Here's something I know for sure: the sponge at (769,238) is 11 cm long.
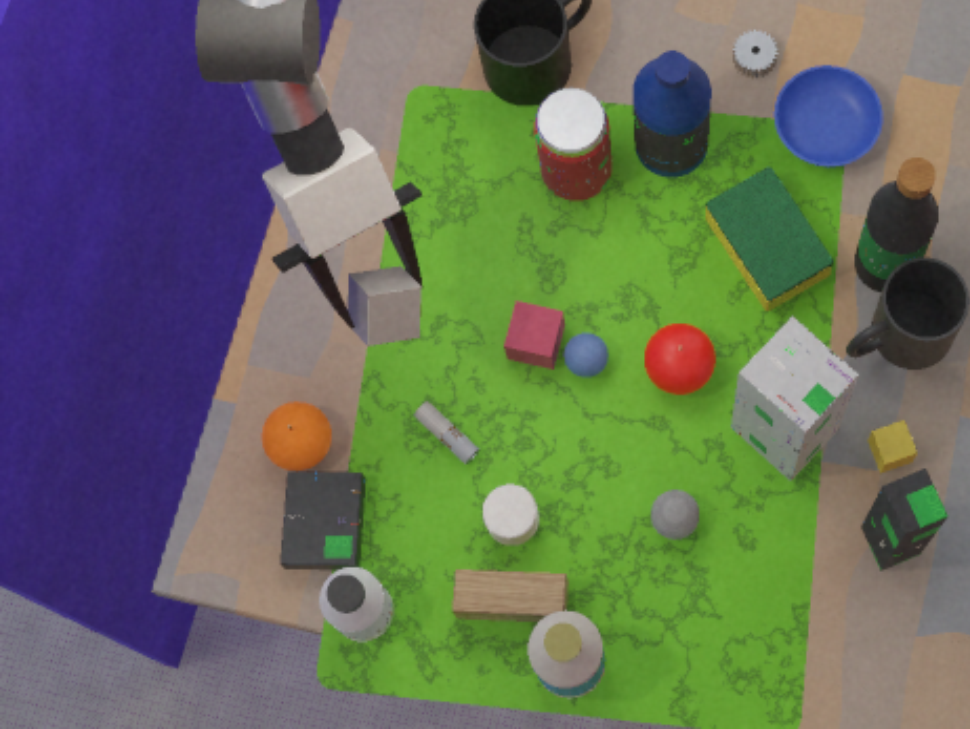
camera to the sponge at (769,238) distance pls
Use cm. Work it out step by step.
True size ≈ 11.0 cm (from the question)
Endpoints: (735, 188), (803, 291)
Size in pixels = sqrt((803 - 735)^2 + (291 - 188)^2) = 123 px
Focal length ≈ 1960 px
Depth = focal length * true size / size in pixels = 1960 * 11.0 / 123 = 175.3 cm
